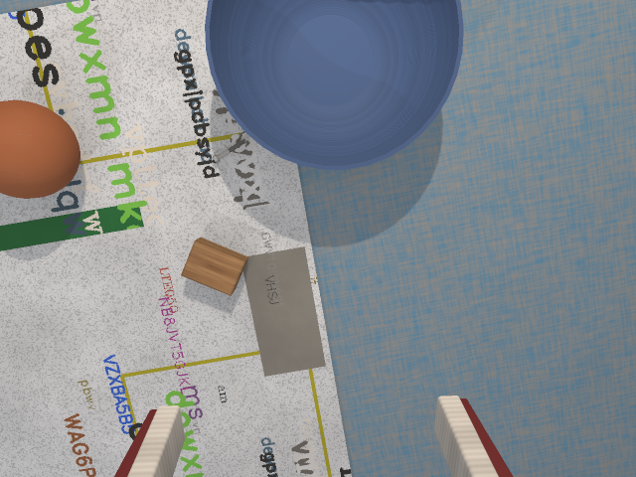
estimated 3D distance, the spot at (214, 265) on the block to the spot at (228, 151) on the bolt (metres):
0.093
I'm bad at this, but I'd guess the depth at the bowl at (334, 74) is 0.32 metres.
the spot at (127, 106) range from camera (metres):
0.331
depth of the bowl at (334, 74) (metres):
0.327
